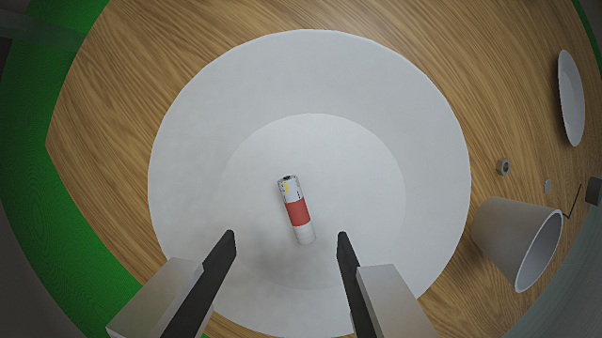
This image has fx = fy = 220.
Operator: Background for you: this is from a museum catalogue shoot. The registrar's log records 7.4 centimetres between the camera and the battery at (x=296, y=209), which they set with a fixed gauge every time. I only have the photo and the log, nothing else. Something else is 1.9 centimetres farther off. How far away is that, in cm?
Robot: 9.3 centimetres
